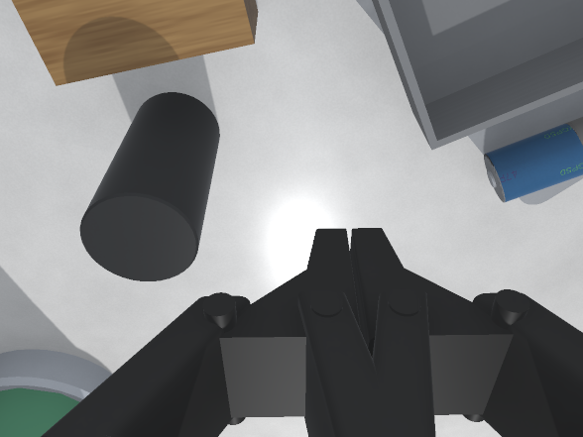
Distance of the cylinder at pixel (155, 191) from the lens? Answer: 5.2 inches
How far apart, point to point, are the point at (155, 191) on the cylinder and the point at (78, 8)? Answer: 2.1 inches
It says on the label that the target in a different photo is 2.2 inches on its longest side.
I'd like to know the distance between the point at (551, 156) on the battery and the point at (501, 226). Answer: 2 inches
